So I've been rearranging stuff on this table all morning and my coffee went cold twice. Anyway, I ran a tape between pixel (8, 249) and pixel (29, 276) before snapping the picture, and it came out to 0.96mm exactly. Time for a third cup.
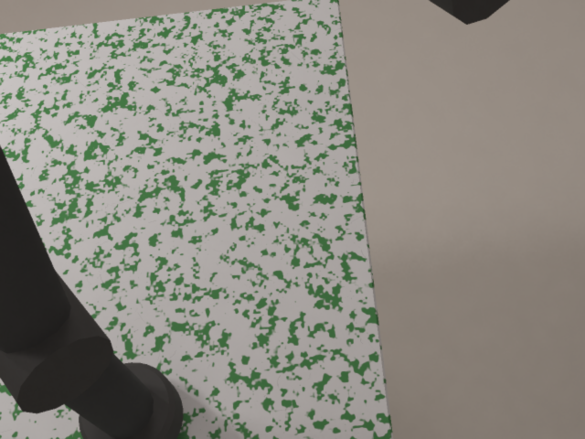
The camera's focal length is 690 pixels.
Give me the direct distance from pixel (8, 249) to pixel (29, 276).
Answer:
Roughly 26mm. The 0.96mm figure must have the wrong number or unit.
